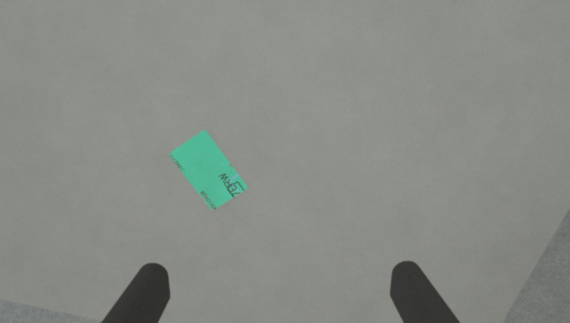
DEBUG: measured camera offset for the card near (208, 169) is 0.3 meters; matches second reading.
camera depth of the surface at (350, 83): 0.281 meters
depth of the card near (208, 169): 0.3 meters
